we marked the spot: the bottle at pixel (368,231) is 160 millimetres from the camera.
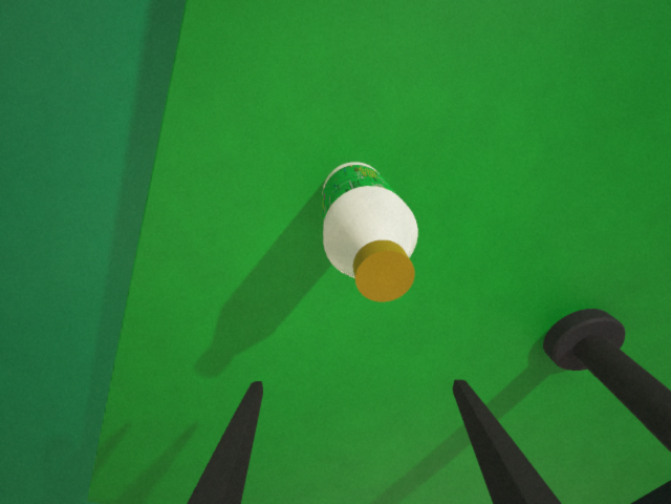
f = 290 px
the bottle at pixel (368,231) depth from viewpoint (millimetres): 160
